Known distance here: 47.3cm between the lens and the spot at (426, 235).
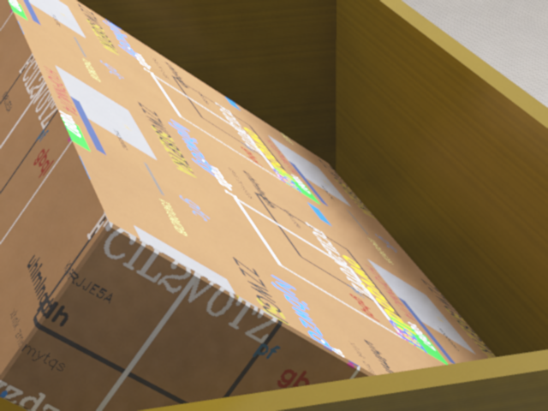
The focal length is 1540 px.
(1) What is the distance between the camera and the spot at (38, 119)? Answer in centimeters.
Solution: 31.9cm.
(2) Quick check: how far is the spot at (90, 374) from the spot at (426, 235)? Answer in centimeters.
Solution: 22.1cm.
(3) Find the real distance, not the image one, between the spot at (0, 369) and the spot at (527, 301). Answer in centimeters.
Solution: 17.9cm.
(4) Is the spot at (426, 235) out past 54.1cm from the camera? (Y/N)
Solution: N.
